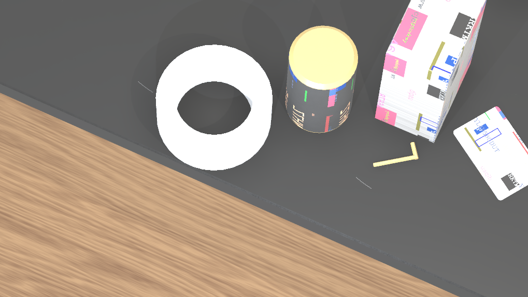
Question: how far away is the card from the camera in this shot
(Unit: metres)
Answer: about 2.46 m

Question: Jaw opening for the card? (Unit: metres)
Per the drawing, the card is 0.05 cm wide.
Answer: 0.05 cm can't be right. It looks like about 0.05 m.

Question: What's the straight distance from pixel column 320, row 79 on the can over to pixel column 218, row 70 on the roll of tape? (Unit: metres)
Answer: about 0.14 m

